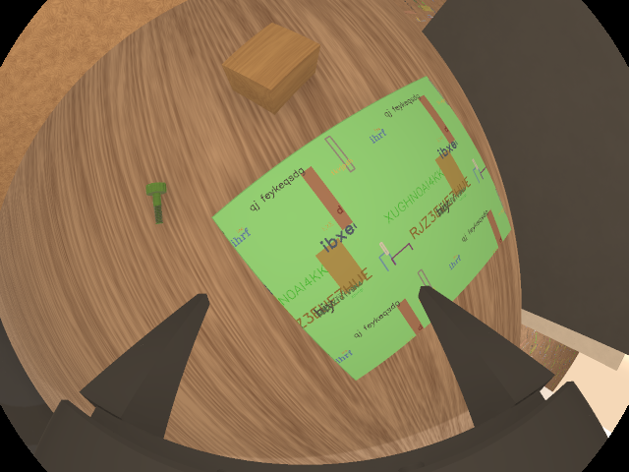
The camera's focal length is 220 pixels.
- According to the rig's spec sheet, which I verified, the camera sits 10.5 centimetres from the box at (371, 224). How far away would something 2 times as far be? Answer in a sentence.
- That would be 21 centimetres.
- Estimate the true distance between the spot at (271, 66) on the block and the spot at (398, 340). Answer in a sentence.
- Between the spot at (271, 66) on the block and the spot at (398, 340), the distance is 17.6 centimetres.
